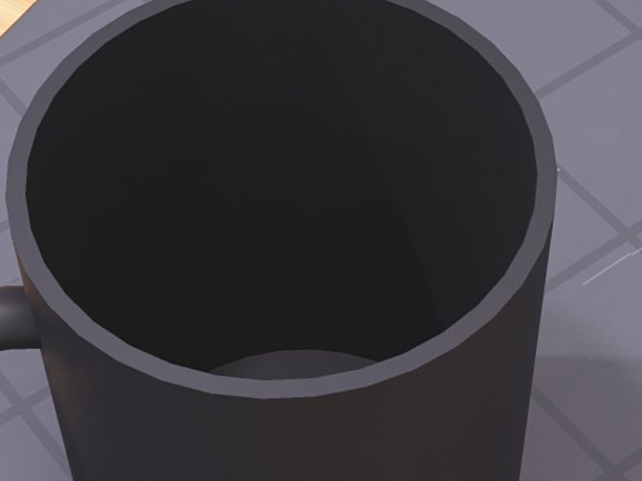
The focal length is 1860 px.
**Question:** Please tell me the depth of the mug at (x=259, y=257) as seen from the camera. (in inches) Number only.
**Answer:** 14.2

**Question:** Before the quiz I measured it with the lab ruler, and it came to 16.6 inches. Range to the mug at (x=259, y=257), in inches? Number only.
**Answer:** 16.6

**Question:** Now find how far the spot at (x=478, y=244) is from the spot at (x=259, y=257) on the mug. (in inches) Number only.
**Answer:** 2.4

